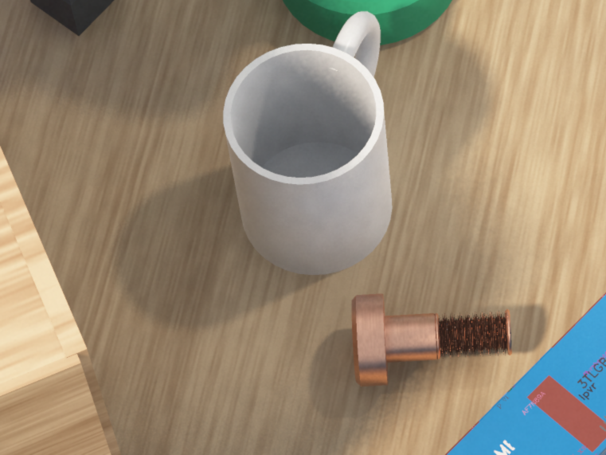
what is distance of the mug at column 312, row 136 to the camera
126 centimeters

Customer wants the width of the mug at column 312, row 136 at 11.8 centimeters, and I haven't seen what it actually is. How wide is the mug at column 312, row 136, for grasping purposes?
6.3 centimeters

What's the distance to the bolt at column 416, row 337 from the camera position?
119.4 centimeters

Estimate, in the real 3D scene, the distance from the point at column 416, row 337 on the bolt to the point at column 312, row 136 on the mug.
11.6 centimeters

